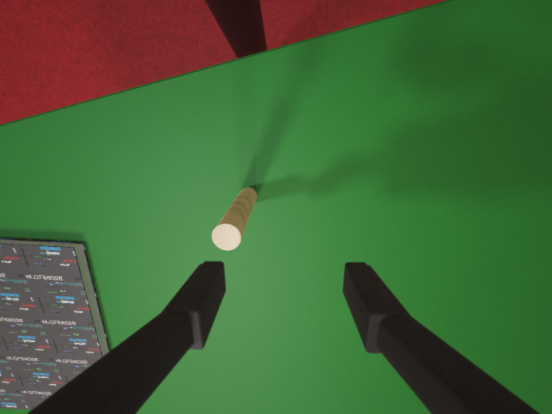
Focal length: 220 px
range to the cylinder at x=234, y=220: 13 cm
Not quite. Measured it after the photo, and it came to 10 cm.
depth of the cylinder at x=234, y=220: 10 cm
